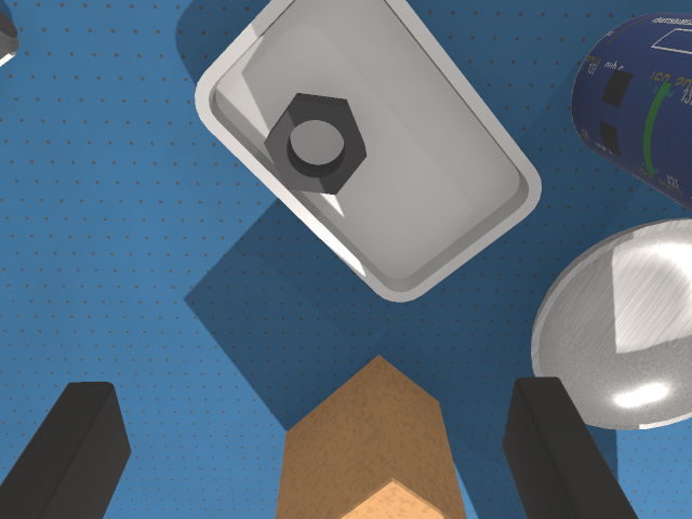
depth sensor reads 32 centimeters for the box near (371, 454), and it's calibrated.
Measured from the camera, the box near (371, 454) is 32 centimeters away.
